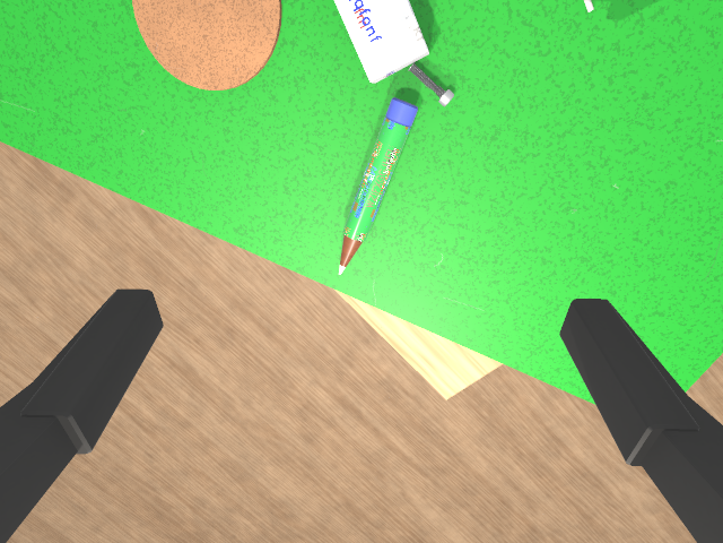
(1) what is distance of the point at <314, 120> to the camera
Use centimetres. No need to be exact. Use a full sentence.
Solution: The distance between the lens and the point at <314, 120> is 29 centimetres.
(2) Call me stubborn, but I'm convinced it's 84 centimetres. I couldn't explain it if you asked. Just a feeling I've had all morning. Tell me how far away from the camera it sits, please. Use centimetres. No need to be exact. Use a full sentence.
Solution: In camera coordinates, the point at <314, 120> has a depth of 29 centimetres.
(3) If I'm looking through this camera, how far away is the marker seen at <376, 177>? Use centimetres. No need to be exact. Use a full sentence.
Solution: The distance between the lens and the marker seen at <376, 177> is 28 centimetres.
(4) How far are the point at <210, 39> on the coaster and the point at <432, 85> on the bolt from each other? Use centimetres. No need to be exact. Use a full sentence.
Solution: The segment joining the point at <210, 39> on the coaster and the point at <432, 85> on the bolt has a length of 14 centimetres.
